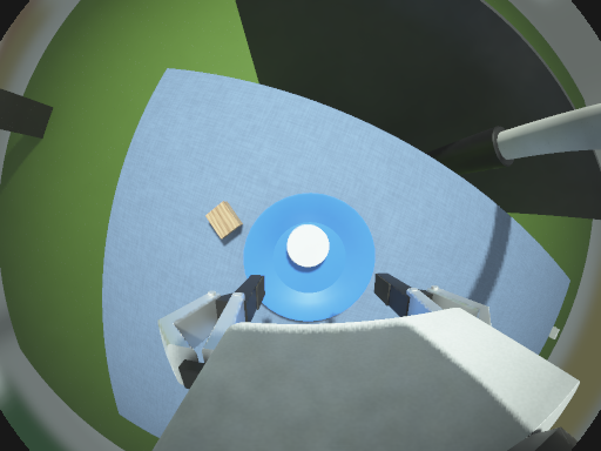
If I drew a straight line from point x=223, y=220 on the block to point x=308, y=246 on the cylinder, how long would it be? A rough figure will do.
5 inches
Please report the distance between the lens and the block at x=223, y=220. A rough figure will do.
12 inches
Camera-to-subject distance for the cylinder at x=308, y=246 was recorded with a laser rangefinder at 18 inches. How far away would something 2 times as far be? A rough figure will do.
36 inches
